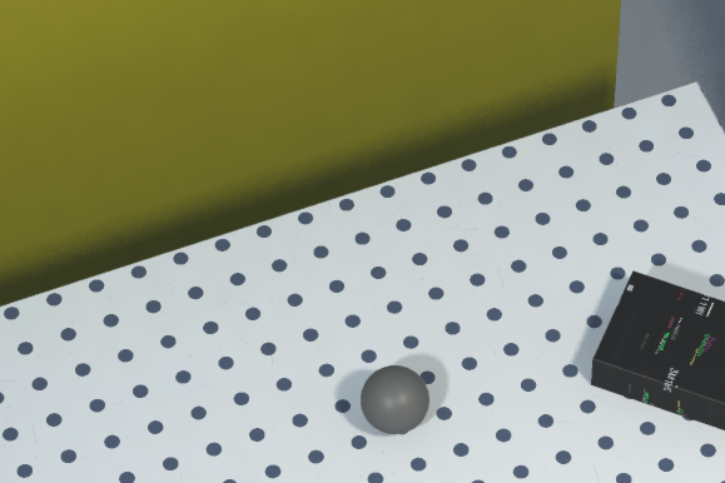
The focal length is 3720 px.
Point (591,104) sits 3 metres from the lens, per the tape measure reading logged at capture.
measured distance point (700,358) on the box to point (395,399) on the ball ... 0.21 metres.
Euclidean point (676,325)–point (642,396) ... 0.05 metres.
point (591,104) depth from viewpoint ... 3 metres.
